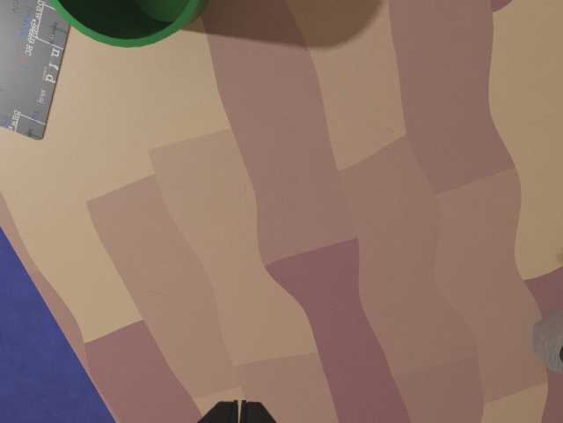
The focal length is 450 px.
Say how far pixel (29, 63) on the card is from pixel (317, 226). I'd say 19.4cm.
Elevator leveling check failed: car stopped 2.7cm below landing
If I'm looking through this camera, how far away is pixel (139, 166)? About 27.6cm.
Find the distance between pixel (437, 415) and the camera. That's 34.3cm.
